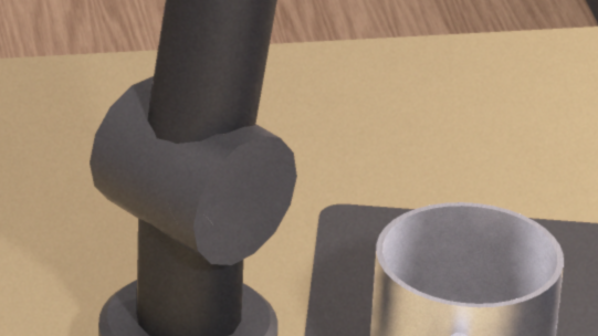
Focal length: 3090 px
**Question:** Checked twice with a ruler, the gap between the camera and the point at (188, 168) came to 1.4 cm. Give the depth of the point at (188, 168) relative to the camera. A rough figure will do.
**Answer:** Roughly 1.4m. The 1.4 cm figure must have the wrong number or unit.

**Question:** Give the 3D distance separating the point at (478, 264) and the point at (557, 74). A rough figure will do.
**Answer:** 0.3m

